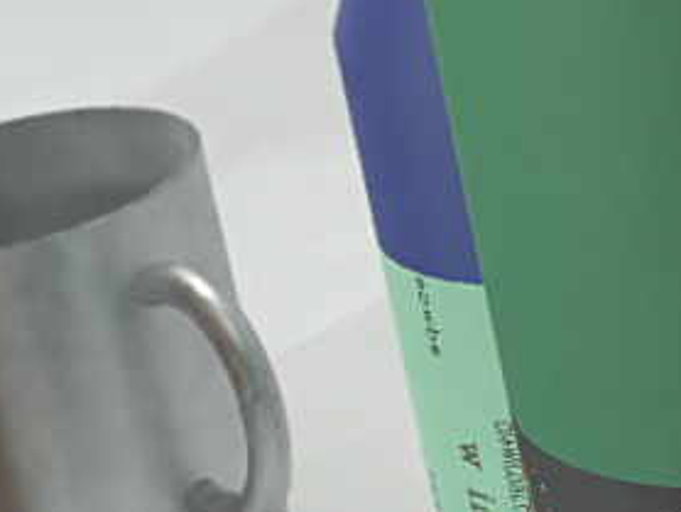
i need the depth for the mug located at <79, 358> I'd estimate 32.2 in.
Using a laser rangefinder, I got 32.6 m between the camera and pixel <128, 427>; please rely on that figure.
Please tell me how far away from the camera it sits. 32.6 m can't be right. It looks like about 32.6 in.
